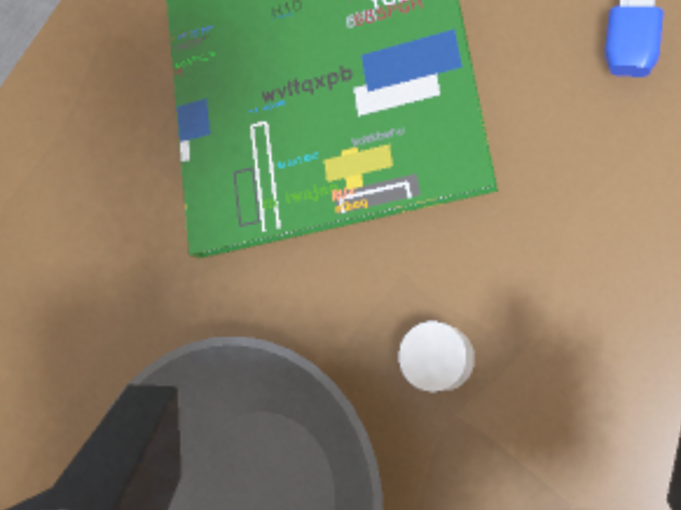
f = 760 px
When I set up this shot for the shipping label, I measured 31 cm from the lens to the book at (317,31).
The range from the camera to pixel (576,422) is 26.3 cm.
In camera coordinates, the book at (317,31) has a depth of 31 cm.
